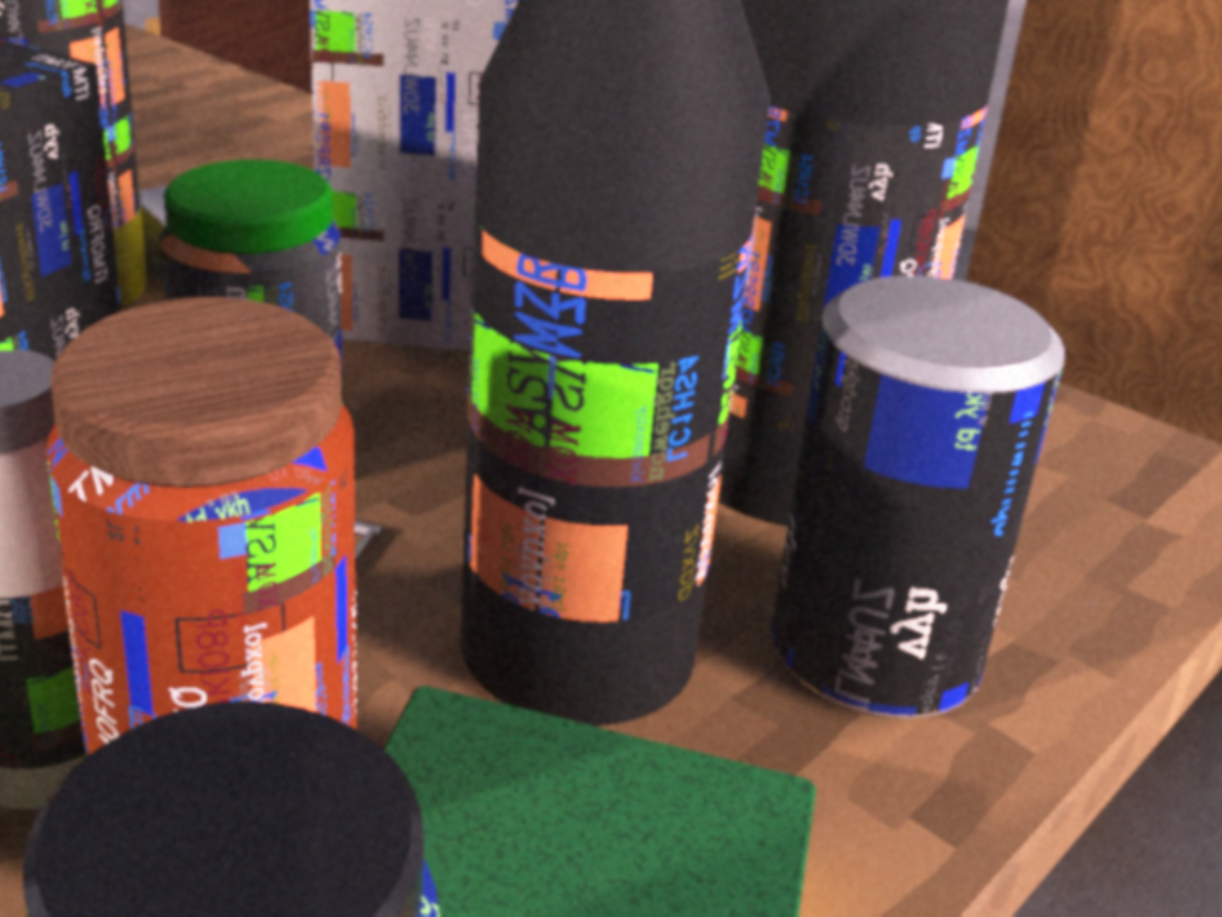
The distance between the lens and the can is 38.8 centimeters.
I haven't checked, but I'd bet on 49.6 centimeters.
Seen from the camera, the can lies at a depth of 38.8 centimeters.
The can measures 6.3 centimeters across.
